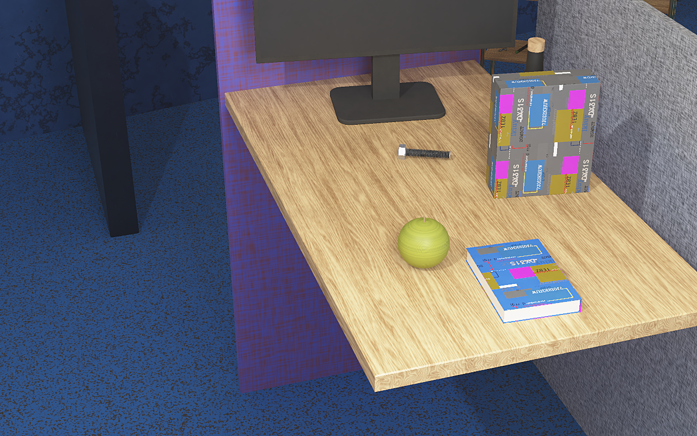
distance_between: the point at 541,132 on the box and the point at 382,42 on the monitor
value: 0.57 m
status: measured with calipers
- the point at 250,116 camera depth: 2.88 m
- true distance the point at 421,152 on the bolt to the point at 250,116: 0.48 m
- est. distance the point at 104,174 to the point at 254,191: 1.16 m
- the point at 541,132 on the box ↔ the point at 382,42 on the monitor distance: 0.57 m
